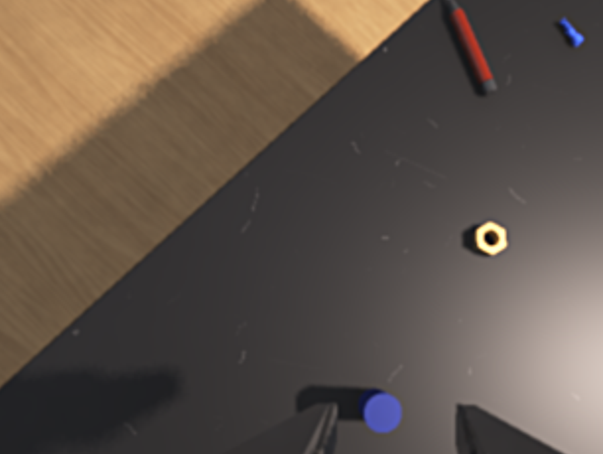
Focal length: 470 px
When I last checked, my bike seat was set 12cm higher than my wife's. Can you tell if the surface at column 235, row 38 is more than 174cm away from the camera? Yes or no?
no

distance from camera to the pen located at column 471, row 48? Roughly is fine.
34cm

